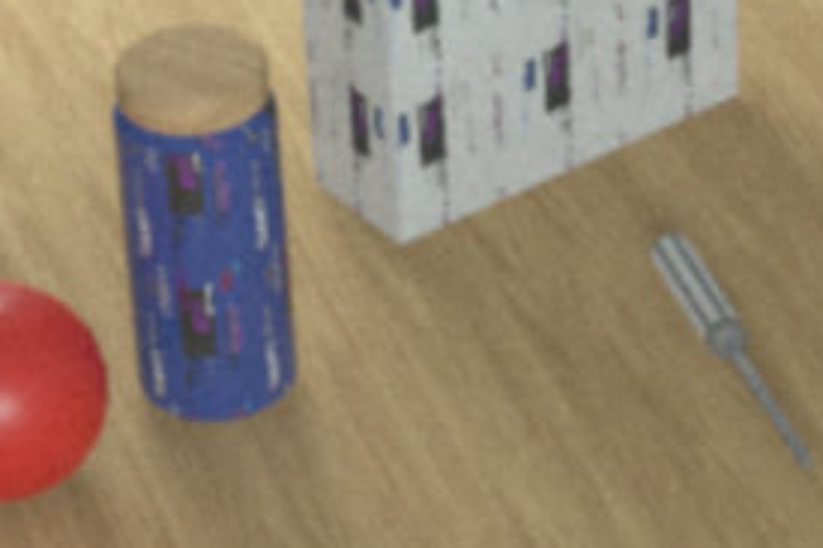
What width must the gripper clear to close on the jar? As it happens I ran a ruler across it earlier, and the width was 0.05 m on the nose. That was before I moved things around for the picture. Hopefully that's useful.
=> 0.05 m
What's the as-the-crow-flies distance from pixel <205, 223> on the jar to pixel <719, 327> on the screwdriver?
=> approx. 0.17 m
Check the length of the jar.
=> approx. 0.13 m
